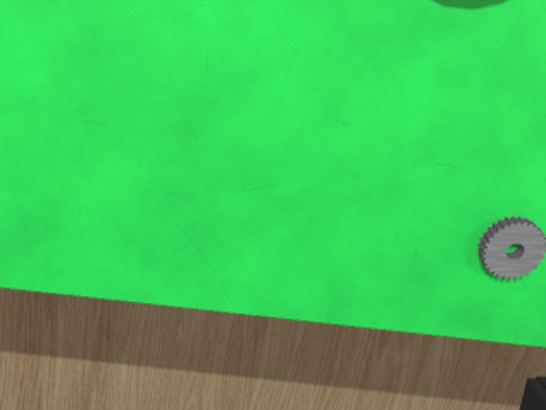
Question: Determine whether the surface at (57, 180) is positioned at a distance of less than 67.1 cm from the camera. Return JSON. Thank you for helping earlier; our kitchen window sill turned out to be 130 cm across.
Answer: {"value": true}

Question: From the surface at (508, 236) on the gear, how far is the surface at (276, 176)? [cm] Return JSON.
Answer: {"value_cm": 14.4}

